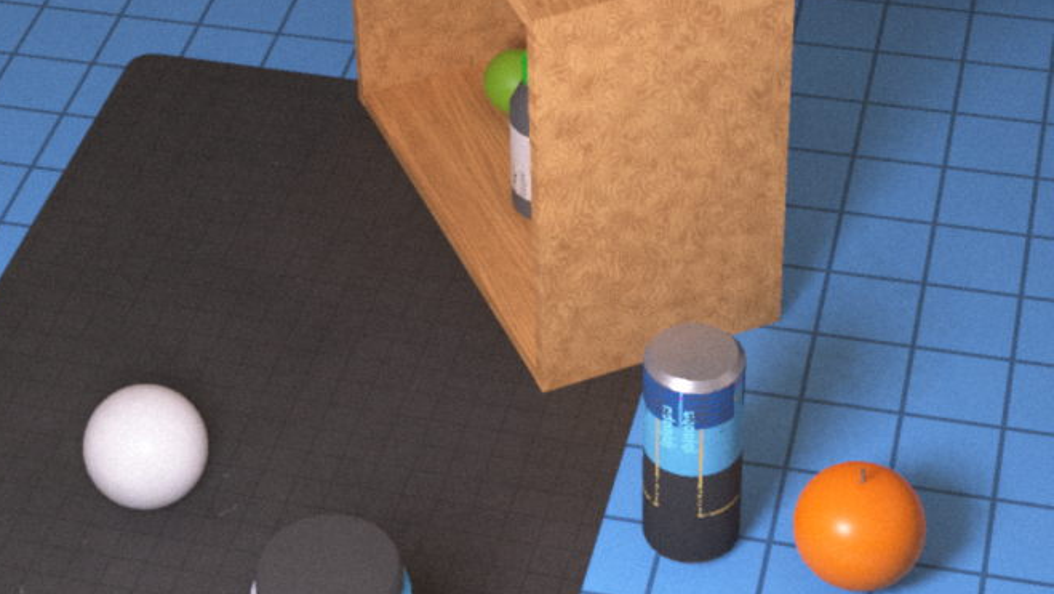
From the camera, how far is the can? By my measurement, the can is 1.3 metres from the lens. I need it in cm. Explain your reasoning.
Depth ≈ 130.0 cm, as given
So the depth is 130.0 cm.
